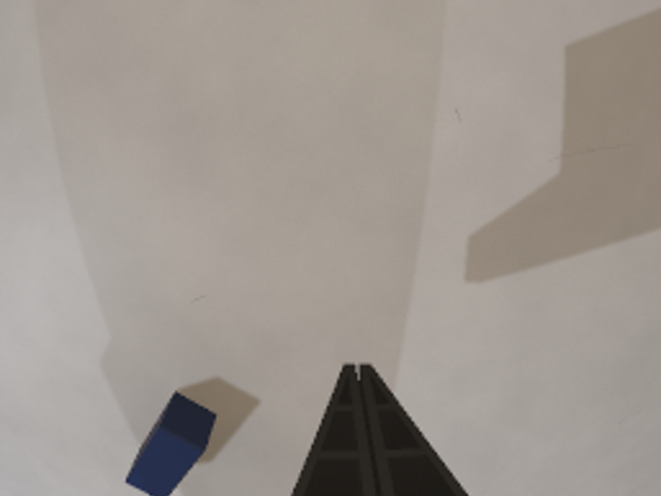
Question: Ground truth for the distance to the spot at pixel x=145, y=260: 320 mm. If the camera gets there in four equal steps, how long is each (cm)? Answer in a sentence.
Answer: That would be 8 centimeters.

